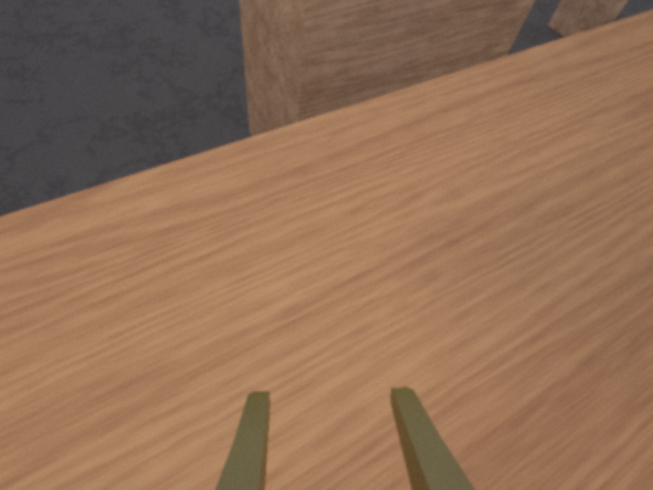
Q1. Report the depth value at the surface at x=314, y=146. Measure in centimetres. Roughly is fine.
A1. 26

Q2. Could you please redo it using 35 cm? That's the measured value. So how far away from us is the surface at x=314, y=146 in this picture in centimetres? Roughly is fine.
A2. 35

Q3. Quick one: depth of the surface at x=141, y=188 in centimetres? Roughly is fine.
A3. 30

